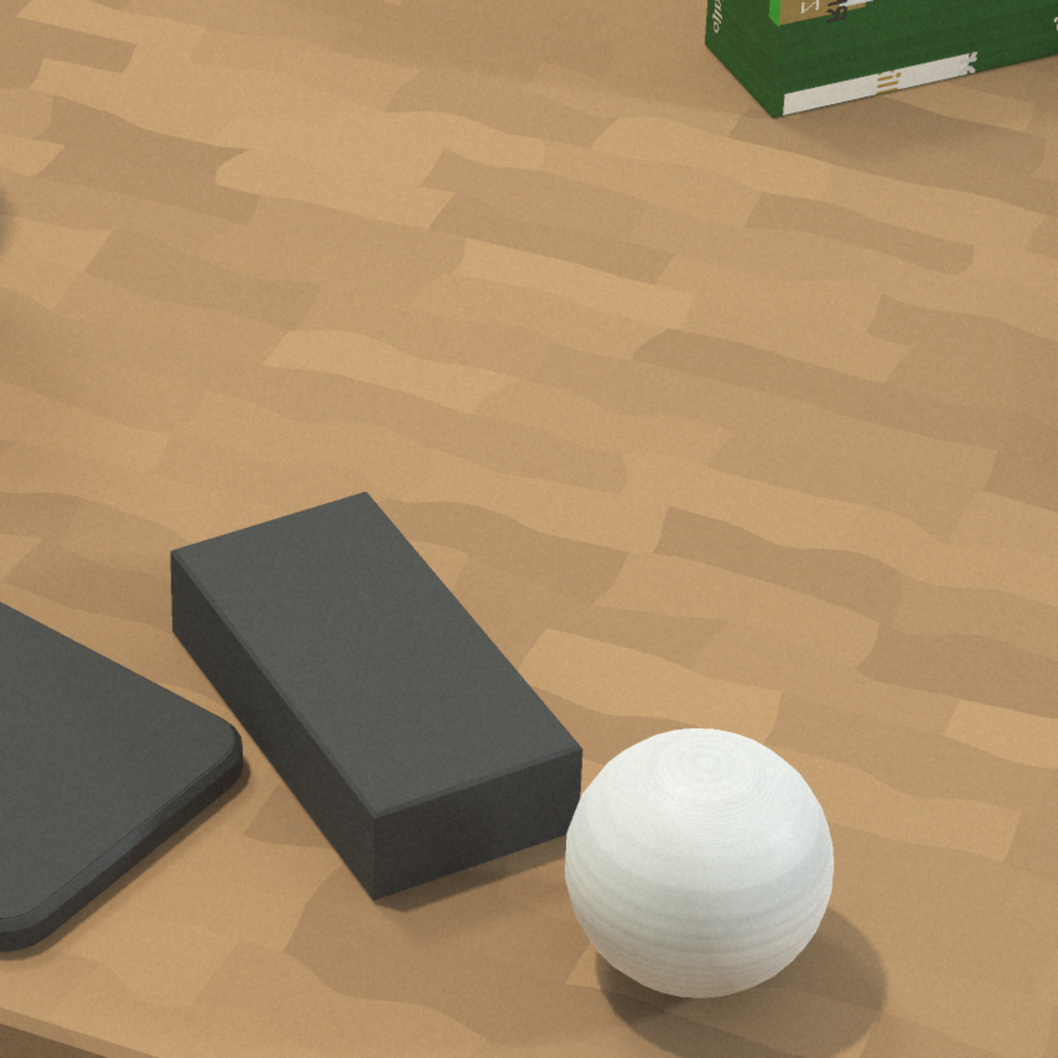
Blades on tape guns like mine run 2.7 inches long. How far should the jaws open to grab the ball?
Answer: It's about 1.9 inches across.
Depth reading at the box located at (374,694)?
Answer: It's about 31.3 inches away.
